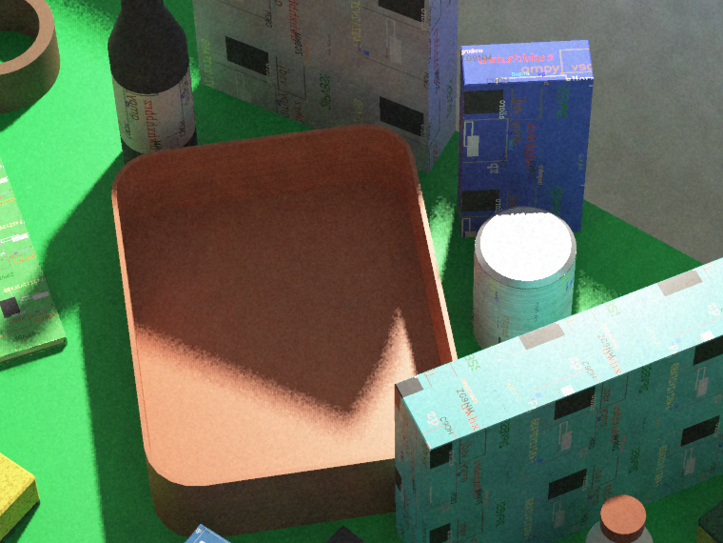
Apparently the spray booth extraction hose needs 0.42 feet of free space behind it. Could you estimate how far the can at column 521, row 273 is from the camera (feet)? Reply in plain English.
6 feet or so.
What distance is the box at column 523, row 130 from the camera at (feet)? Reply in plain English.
Depth: 6 feet.
